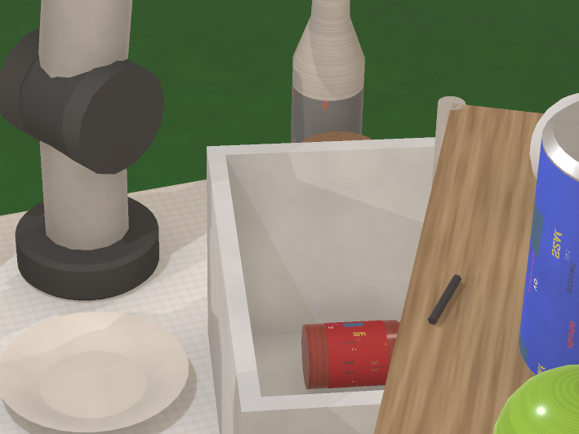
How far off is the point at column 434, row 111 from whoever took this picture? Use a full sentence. The z-distance from the camera to the point at column 434, row 111 is 315.7 cm.
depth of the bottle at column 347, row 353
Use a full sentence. The distance between the lens and the bottle at column 347, row 353 is 132.1 cm.
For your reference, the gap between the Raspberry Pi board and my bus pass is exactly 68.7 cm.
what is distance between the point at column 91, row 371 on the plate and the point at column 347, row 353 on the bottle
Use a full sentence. The direct distance between the point at column 91, row 371 on the plate and the point at column 347, row 353 on the bottle works out to 19.6 cm.
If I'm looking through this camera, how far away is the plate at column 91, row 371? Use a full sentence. The distance between the lens and the plate at column 91, row 371 is 136 cm.
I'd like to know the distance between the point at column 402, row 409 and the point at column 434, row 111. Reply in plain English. Straight-line distance, the point at column 402, row 409 to the point at column 434, row 111: 244.9 cm.
